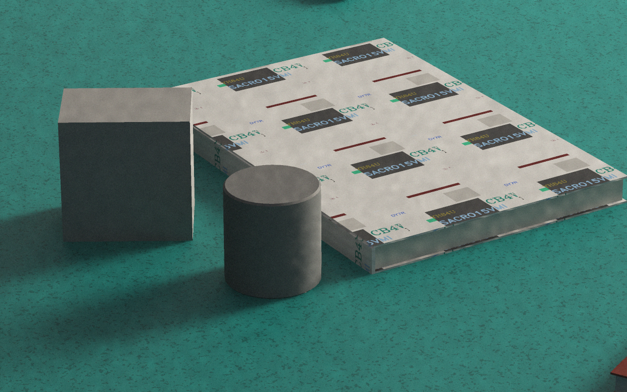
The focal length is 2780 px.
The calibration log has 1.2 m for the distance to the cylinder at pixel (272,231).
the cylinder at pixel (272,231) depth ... 1.2 m
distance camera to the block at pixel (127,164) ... 1.3 m
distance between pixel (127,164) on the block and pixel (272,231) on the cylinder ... 0.1 m
